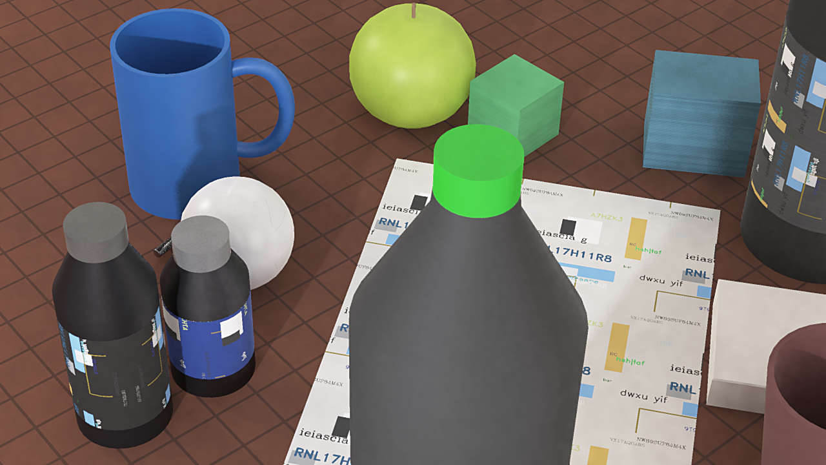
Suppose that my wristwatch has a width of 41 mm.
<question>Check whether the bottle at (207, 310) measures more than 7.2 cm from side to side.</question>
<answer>no</answer>
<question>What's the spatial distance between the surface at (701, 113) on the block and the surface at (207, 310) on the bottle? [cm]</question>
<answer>35.2</answer>
